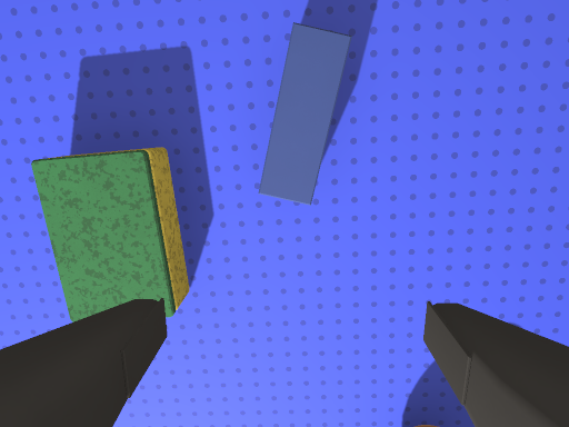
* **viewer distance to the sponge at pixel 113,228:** 21.9 cm
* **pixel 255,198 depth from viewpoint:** 24.9 cm
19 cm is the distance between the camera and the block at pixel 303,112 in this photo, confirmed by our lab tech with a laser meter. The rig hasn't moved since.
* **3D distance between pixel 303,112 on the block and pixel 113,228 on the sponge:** 13.2 cm
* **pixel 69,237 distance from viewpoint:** 21.8 cm
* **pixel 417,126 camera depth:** 23.1 cm
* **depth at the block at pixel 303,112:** 19 cm
